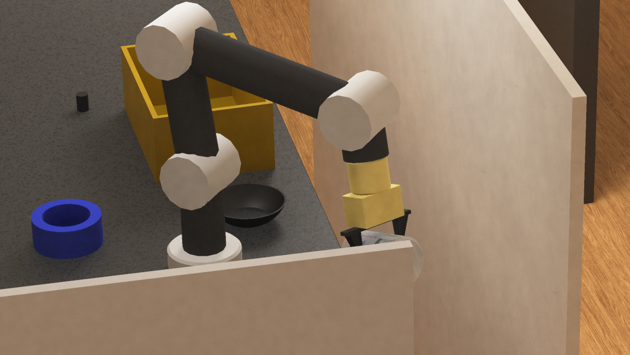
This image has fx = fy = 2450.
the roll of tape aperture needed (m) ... 0.11
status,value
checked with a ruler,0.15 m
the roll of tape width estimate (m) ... 0.15
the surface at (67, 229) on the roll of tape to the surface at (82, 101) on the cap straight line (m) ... 0.72
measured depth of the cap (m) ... 5.9
